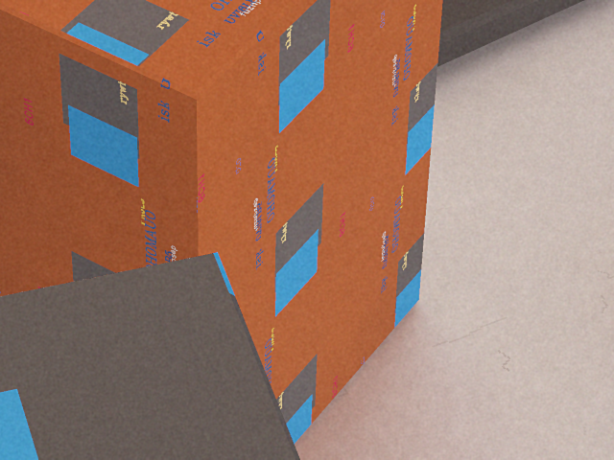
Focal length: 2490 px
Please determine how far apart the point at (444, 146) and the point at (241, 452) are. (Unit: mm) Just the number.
352
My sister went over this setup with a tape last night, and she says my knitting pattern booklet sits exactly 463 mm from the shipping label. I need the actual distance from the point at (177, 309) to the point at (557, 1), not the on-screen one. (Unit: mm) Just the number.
380
